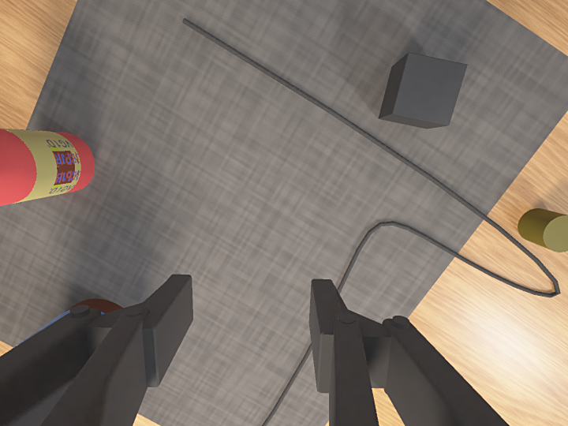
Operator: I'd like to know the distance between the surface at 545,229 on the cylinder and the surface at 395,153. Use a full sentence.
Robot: The 3D distance between the surface at 545,229 on the cylinder and the surface at 395,153 comes to 10 cm.
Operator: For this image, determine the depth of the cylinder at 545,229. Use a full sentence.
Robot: Along the camera's viewing axis, the cylinder at 545,229 is 20 cm out.
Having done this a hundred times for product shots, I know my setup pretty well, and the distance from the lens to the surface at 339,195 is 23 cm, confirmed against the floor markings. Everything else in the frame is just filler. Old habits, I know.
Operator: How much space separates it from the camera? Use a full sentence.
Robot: The surface at 339,195 sits 23 cm from the camera.
